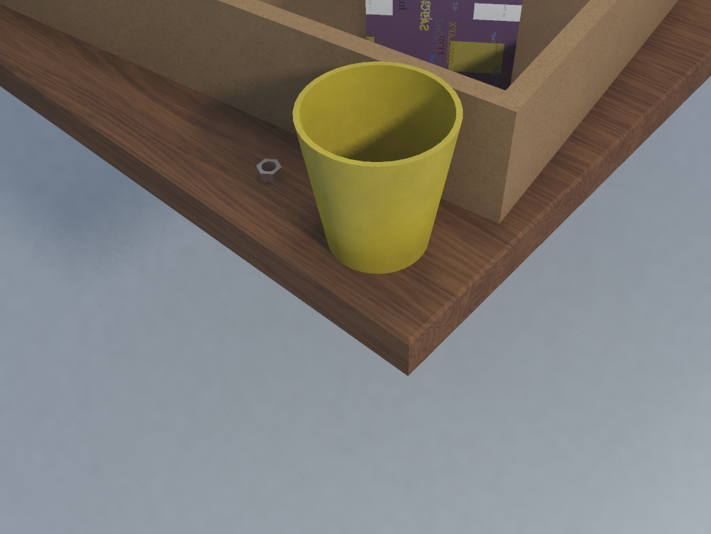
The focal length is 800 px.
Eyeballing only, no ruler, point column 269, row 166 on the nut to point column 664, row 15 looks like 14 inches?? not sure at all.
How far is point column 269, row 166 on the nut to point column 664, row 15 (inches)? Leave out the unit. 12.2
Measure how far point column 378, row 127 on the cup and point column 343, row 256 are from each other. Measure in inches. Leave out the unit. 2.7
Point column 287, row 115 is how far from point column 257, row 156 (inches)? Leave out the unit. 1.2
